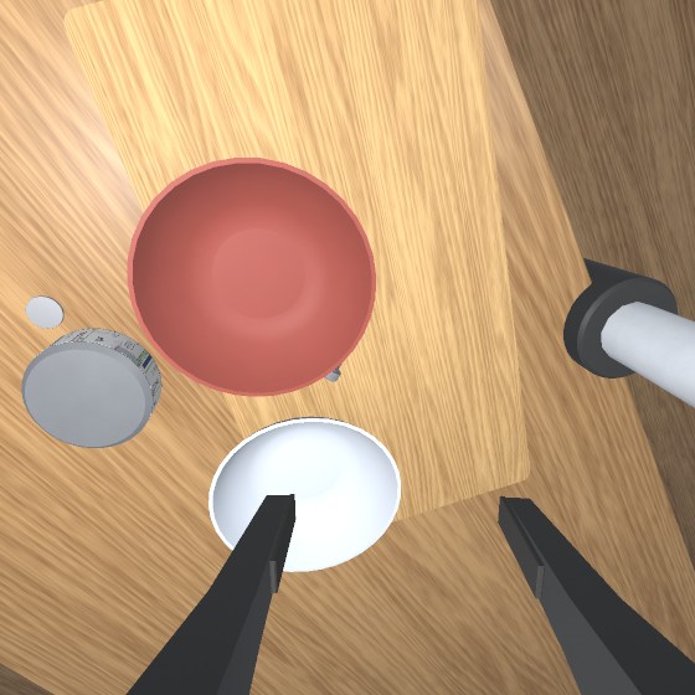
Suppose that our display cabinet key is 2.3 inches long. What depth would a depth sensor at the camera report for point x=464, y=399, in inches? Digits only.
15.4
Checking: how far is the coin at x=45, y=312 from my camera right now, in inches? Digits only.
12.3
